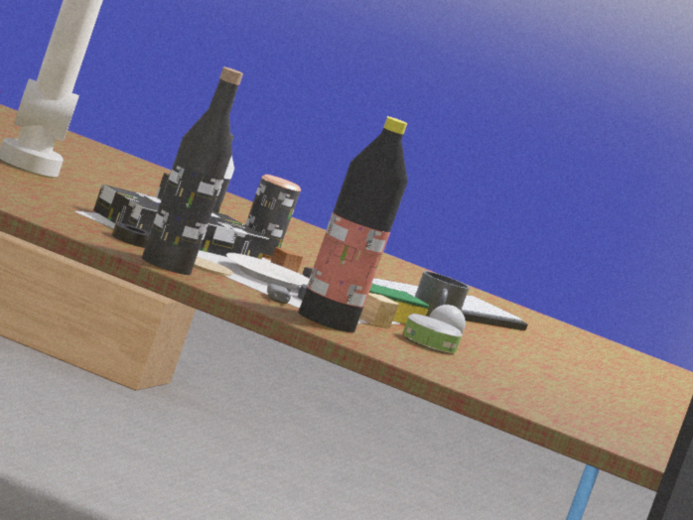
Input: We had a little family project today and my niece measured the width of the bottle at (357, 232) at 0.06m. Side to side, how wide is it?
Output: 0.06m
